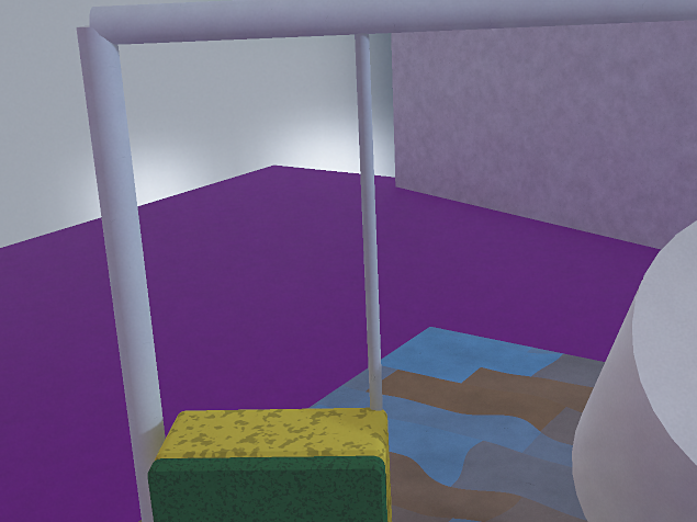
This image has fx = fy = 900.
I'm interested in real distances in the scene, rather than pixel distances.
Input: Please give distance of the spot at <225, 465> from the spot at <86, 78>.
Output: 10.9 centimetres
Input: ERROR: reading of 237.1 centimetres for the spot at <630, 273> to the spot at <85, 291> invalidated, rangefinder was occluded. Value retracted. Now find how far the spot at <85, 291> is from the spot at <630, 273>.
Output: 236.8 centimetres
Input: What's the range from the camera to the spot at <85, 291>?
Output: 393.5 centimetres
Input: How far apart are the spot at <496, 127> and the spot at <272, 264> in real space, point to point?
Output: 149.3 centimetres
